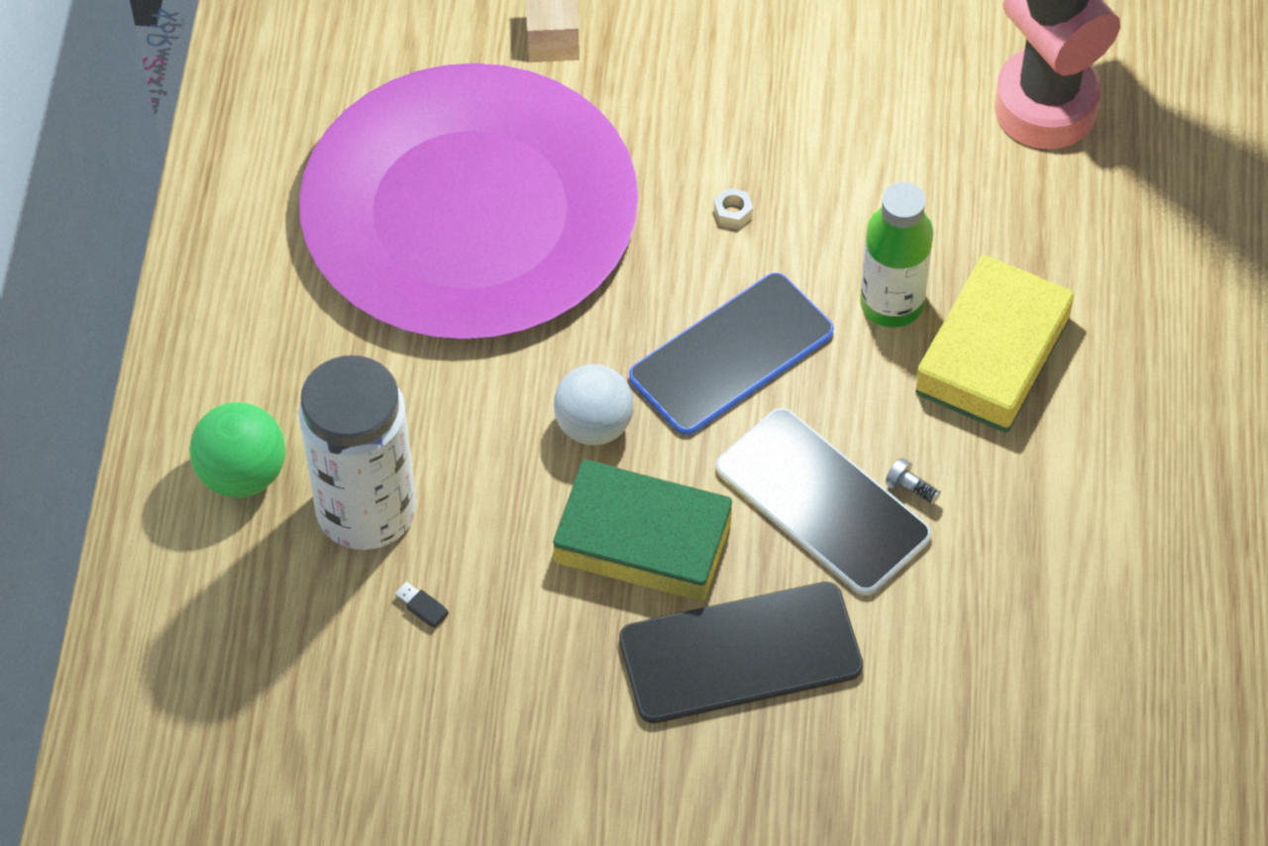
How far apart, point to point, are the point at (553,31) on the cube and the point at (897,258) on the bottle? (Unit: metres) 0.35
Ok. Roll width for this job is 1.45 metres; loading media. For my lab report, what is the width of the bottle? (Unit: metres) 0.05
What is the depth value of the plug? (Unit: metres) 2.17
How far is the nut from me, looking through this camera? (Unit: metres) 2.35
